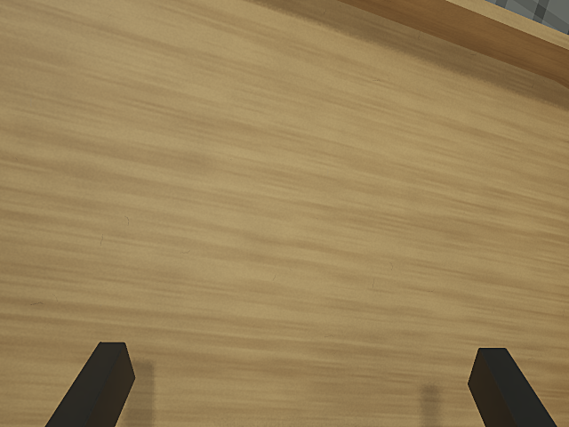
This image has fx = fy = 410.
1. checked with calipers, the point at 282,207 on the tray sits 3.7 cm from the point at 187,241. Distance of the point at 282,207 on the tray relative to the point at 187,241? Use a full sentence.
As the crow flies, the point at 282,207 on the tray to the point at 187,241 is 3.7 cm.
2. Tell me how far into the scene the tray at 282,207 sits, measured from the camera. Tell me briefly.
The tray at 282,207 is at a depth of 15.3 cm.
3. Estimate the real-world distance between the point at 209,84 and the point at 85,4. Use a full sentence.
Taking depth into account, the point at 209,84 and the point at 85,4 are 4.6 cm apart.
